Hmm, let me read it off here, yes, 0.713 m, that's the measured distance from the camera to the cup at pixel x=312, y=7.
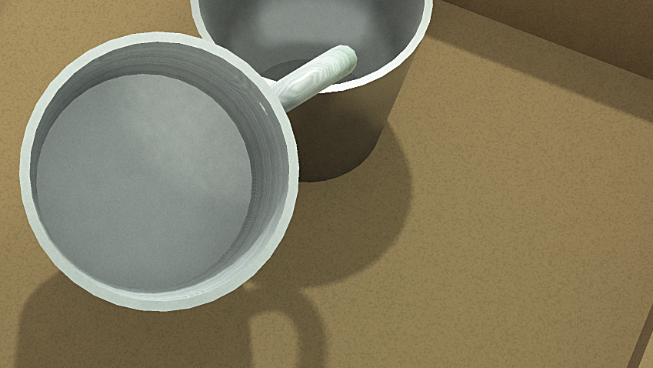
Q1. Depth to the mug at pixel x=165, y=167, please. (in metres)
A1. 0.616

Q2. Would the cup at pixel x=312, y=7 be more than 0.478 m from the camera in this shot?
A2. Yep.

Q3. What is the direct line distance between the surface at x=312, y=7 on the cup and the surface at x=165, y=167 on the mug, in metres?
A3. 0.144

